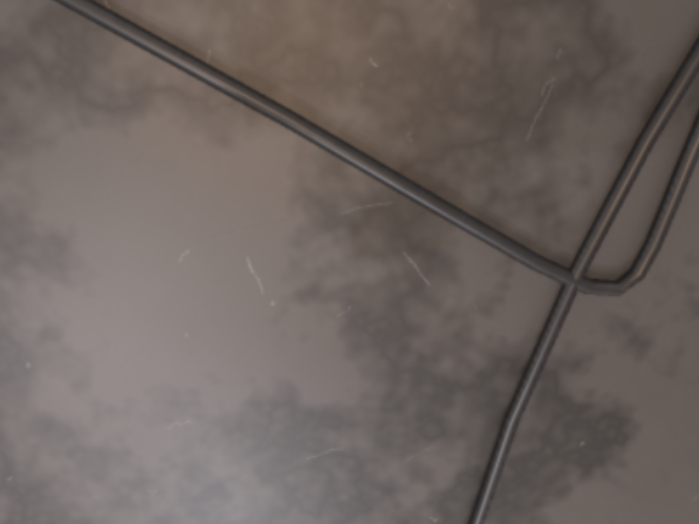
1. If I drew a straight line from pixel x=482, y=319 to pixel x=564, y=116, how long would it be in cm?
roughly 5.8 cm
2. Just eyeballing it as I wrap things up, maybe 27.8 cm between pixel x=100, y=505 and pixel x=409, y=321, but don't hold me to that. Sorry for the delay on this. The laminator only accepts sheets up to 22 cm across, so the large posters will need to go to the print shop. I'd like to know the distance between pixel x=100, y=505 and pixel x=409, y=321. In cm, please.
roughly 10.8 cm
